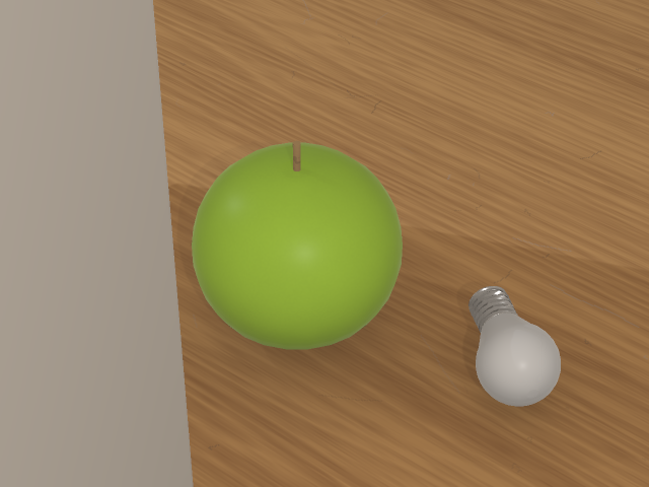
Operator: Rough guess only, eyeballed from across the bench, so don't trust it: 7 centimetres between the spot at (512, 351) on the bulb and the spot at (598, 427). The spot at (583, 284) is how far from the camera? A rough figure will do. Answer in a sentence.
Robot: In camera coordinates, the spot at (583, 284) has a depth of 49 centimetres.
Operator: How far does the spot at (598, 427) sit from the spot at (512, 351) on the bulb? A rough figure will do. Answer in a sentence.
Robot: The Euclidean distance from the spot at (512, 351) on the bulb to the spot at (598, 427) measures 4 centimetres.
